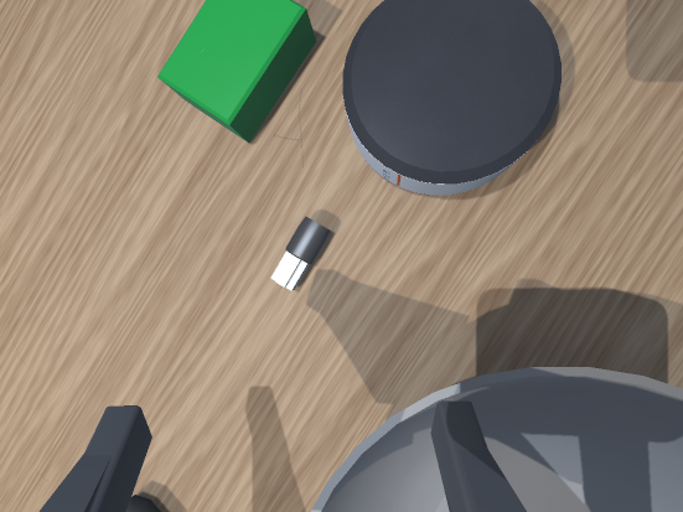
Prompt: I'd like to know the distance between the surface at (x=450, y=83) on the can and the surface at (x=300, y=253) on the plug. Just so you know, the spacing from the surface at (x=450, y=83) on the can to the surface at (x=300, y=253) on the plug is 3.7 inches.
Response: It's 3.7 inches, as stated.

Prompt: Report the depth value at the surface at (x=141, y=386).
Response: The camera is 8.6 inches from the surface at (x=141, y=386).

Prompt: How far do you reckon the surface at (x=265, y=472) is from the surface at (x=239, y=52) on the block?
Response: Straight line: 7.7 inches.

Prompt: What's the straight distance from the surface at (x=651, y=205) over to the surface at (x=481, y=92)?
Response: It comes to 3.7 inches.

